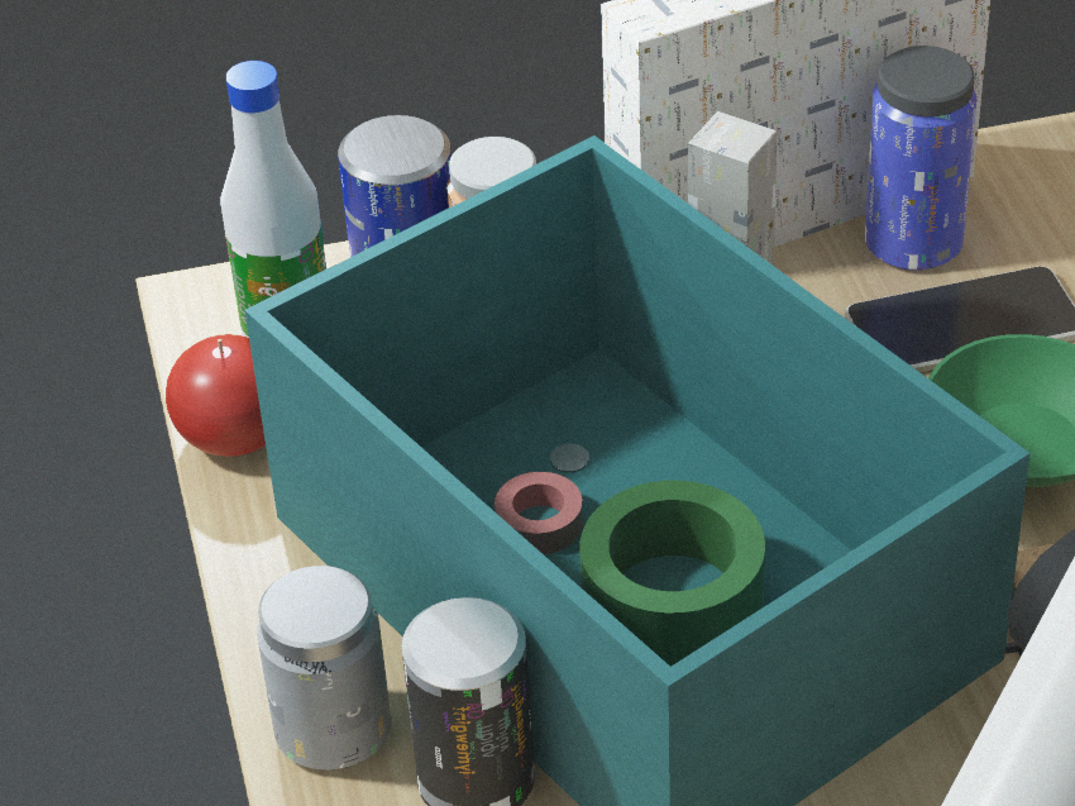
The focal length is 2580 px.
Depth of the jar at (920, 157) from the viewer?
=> 1.7 metres
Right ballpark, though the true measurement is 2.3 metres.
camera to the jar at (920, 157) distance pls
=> 2.3 metres
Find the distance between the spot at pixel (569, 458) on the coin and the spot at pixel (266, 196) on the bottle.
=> 0.3 metres
